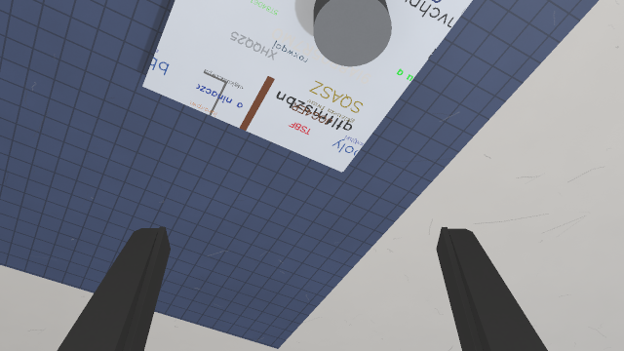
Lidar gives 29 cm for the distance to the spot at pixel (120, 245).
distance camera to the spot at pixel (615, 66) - 22 cm
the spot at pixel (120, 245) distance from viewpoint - 29 cm
